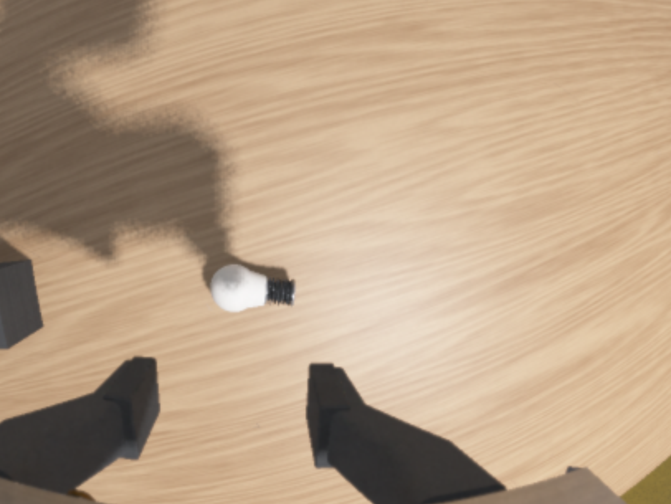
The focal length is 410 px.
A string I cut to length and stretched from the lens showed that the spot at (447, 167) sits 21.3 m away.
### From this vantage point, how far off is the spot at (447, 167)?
Roughly 21.3 cm. The 21.3 m figure must have the wrong number or unit.

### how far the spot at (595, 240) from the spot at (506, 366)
Approx. 10.1 cm.

